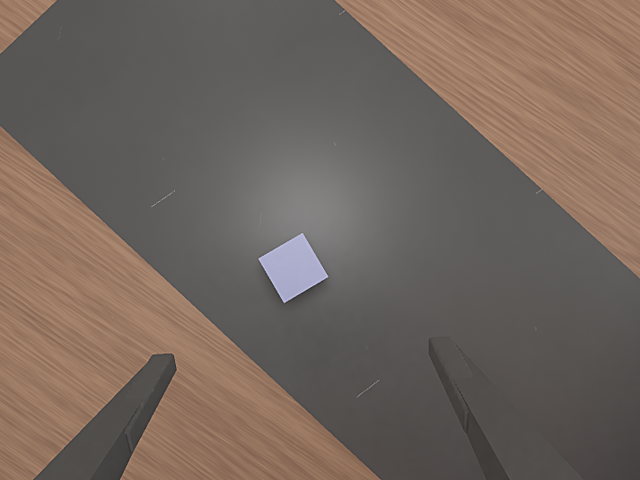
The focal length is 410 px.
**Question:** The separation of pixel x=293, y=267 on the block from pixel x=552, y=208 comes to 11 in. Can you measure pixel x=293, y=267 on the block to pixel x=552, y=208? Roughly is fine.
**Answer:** 11 in

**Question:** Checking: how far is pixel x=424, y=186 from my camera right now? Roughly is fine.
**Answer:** 17 in

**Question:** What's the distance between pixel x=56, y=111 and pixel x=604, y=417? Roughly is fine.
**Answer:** 25 in

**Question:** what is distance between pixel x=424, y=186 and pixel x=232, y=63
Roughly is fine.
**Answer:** 9 in

